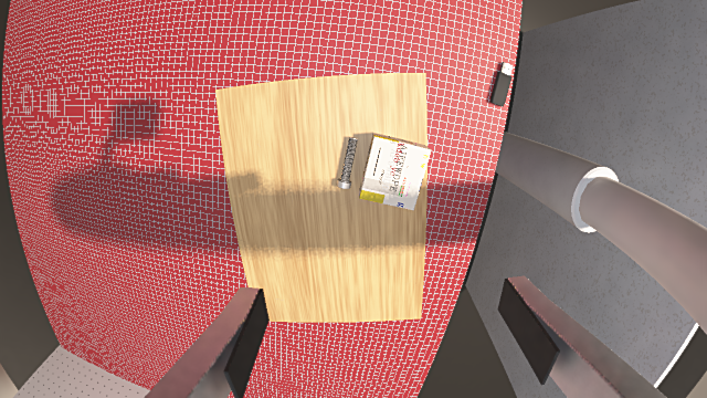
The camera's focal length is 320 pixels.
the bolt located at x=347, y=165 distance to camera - 33 cm
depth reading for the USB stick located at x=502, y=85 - 30 cm
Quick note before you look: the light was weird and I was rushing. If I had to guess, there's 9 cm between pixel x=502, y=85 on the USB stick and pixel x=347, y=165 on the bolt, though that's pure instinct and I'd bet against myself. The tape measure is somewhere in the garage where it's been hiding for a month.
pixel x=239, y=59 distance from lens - 31 cm
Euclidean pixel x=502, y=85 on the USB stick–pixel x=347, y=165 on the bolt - 19 cm
